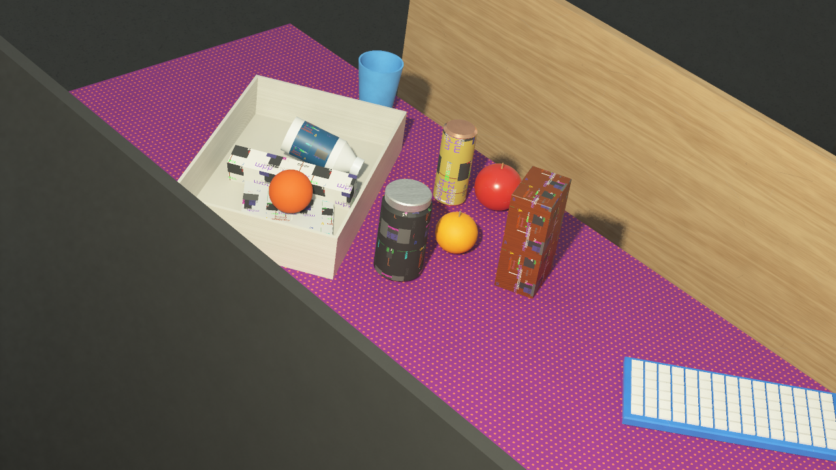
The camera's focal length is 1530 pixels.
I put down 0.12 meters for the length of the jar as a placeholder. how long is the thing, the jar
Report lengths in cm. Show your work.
Distance ≈ 221.6 cm
Endpoints: (395, 281), (410, 180)
Size in pixels = √((410 − 395)² + (281 − 180)²) = 102 px
True size = distance × size in pixels ÷ focal length = 221.6 × 102 ÷ 1530 = 14.8 cm
